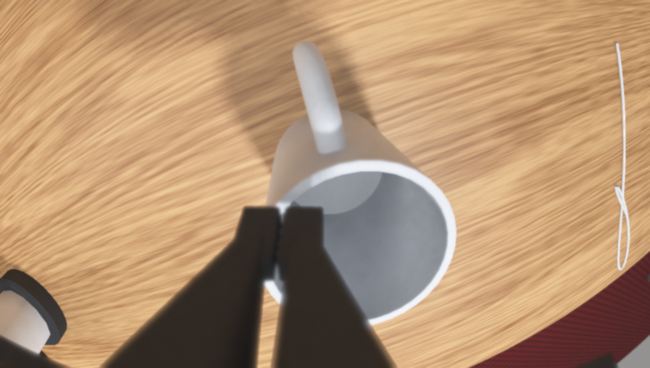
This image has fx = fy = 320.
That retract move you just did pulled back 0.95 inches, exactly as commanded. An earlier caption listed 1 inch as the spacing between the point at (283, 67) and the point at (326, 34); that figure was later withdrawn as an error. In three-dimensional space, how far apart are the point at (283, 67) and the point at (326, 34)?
about 1.2 inches
